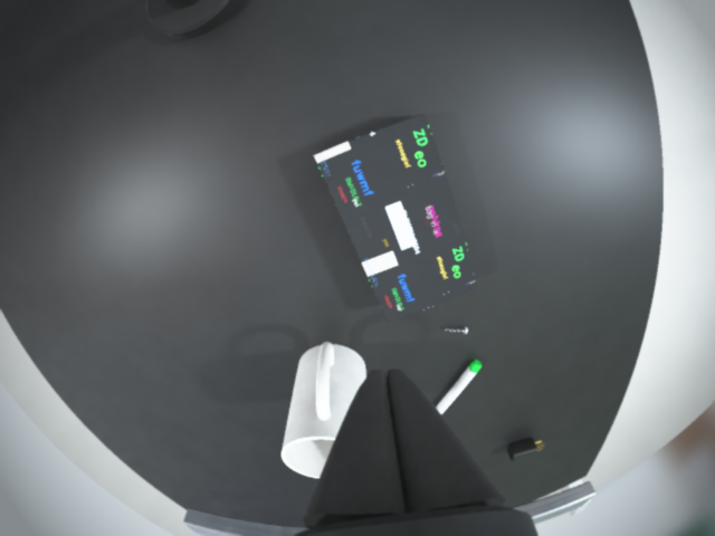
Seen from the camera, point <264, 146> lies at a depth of 22.6 centimeters.
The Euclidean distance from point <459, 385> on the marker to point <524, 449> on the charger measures 22.8 centimeters.
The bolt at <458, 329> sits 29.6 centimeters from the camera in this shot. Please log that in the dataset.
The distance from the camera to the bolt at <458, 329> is 29.6 centimeters.
